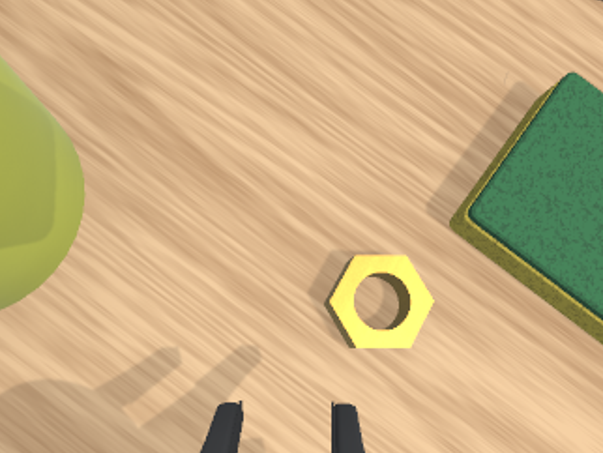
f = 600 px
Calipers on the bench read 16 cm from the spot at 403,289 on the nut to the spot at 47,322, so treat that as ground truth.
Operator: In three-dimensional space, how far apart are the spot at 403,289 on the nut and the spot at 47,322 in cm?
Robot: 16
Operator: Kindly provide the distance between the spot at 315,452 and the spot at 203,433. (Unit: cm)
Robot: 5.1
